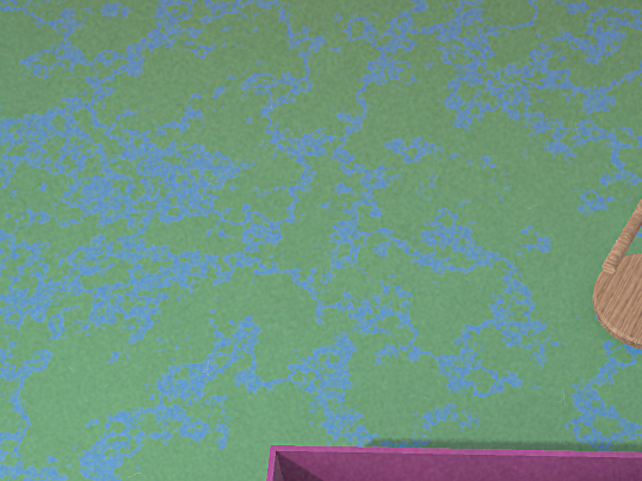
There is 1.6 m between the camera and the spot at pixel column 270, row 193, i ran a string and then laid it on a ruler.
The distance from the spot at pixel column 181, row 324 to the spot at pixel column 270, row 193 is 0.22 m.
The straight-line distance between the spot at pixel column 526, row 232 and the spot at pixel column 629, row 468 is 0.42 m.
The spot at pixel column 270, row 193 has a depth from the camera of 1.6 m.
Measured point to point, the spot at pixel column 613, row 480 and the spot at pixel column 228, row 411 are 0.46 m apart.
